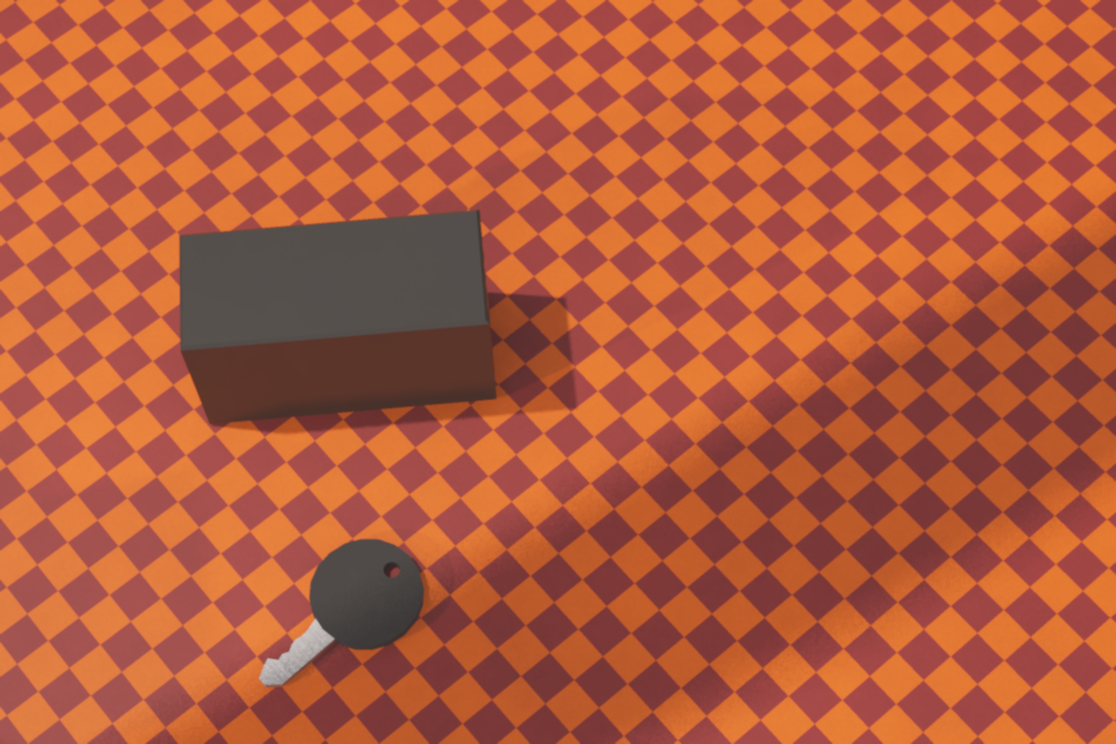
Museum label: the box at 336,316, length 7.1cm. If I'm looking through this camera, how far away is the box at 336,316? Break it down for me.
True span = 7.1 cm (as stated)
Opposite edges: (180, 330), (488, 304)
Apparent span = sqrt((488 - 180)^2 + (330 - 304)^2) = 309 px
Focal length ≈ 2100 px
Depth = focal length * true span / apparent span = 2100 * 7.1 / 309 = 48.3 cm
